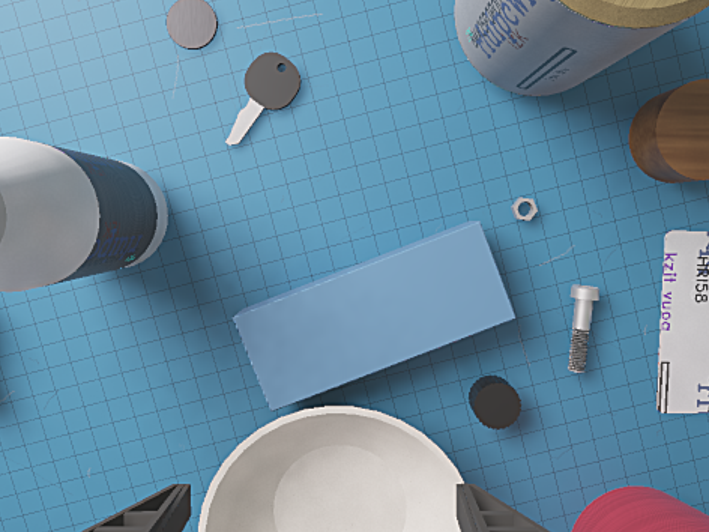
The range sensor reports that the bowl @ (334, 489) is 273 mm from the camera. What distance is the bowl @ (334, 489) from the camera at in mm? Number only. 273
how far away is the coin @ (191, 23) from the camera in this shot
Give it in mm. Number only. 259
